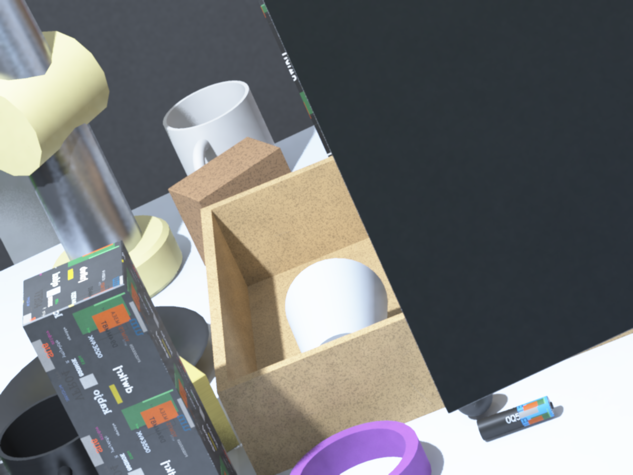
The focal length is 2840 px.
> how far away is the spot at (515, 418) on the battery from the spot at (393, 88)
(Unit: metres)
about 0.39 metres
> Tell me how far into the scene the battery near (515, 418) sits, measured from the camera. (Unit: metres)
about 1.86 metres
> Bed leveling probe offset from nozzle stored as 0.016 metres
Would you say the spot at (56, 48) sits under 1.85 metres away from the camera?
no
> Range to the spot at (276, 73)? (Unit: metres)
about 4.44 metres
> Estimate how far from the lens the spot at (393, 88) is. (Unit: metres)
about 1.54 metres
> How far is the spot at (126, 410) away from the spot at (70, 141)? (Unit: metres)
about 0.44 metres
